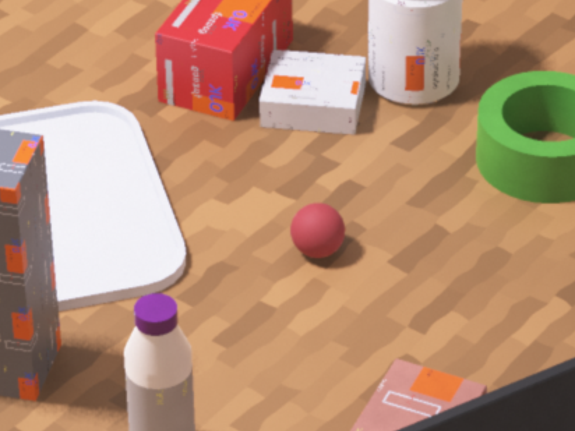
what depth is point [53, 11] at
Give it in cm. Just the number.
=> 239
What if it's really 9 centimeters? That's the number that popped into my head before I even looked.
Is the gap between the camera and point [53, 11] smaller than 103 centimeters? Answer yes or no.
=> No
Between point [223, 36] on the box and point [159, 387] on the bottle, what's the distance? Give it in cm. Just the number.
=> 43
